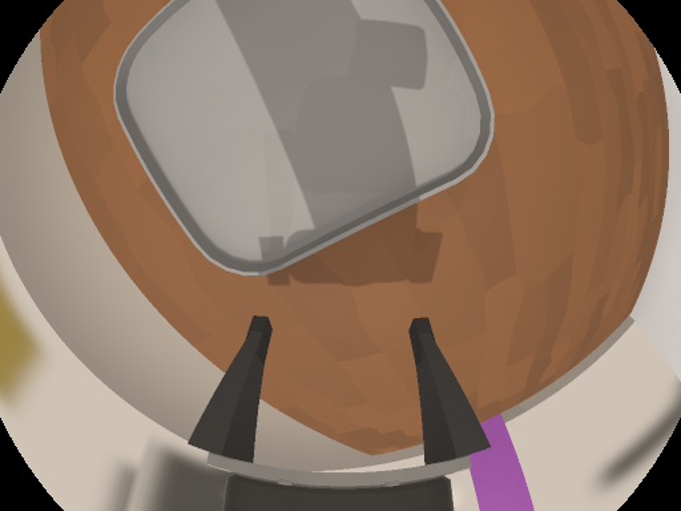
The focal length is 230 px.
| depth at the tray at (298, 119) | 4 inches |
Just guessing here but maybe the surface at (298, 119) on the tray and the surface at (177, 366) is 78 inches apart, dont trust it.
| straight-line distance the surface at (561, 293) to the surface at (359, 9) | 11.8 inches |
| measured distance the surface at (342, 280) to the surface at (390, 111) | 4.1 inches |
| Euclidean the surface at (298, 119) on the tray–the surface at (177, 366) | 75.8 inches |
